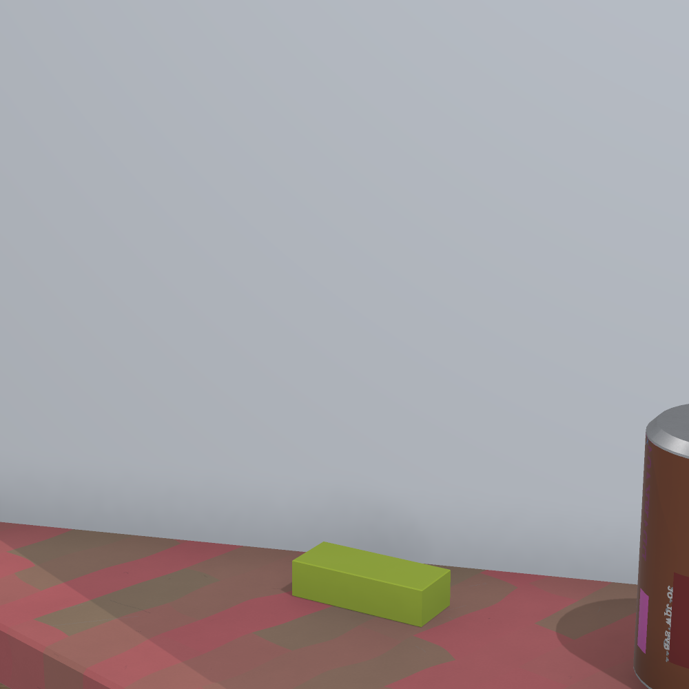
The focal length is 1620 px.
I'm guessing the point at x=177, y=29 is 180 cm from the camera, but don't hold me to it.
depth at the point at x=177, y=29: 75.2 cm
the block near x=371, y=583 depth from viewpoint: 72.4 cm
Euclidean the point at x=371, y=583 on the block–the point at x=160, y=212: 20.4 cm
